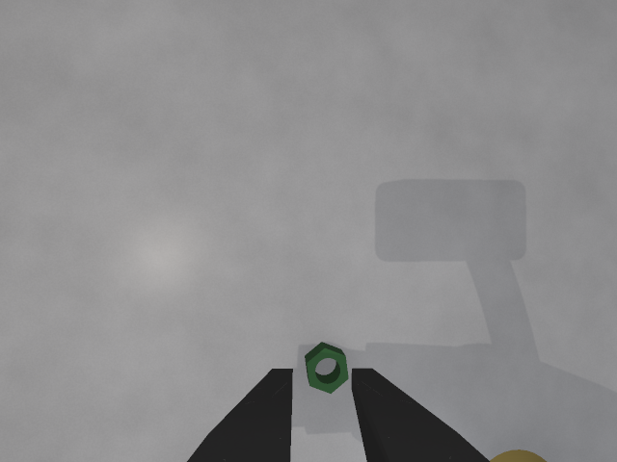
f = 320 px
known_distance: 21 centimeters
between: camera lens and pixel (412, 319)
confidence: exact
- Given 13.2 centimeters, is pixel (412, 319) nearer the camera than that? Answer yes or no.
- No
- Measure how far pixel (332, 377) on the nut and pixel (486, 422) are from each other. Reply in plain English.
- It comes to 11.3 centimeters.
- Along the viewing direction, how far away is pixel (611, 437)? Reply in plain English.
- The camera is 22.5 centimeters from pixel (611, 437).
